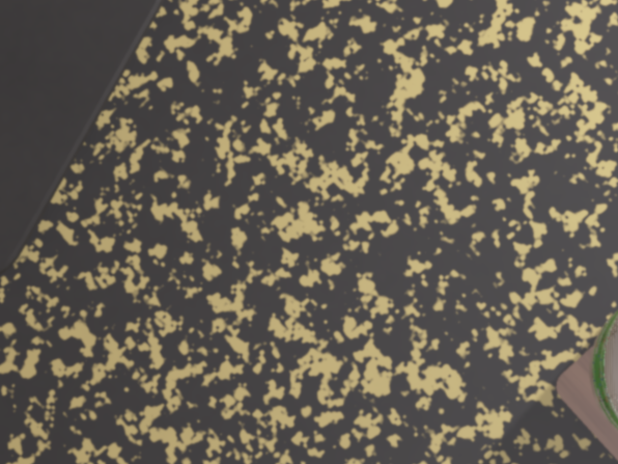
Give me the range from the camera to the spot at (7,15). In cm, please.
That's 94.7 cm.
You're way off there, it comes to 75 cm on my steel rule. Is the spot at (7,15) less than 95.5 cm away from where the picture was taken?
Yes
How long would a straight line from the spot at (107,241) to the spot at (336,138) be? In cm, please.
11.7 cm
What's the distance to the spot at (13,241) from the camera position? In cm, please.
Depth: 73.8 cm.
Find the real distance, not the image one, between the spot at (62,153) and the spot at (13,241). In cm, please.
I get 4.7 cm.
